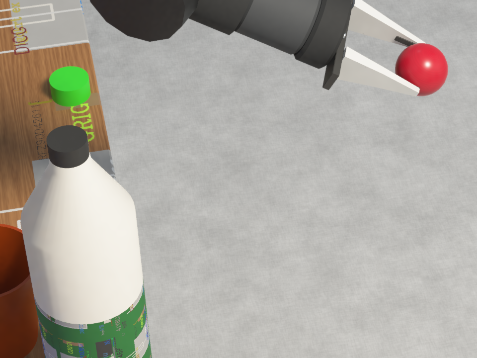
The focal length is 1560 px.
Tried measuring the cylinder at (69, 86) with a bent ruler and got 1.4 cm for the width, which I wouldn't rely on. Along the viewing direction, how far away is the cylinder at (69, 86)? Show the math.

Actual size ≈ 4.0 cm
Opposite edges: (50, 89), (89, 83)
Size in pixels = √((89 − 50)² + (89 − 83)²) = 39 px
Depth = focal length × actual size / size in pixels = 1560 × 4.0 / 39 = 160.0 cm
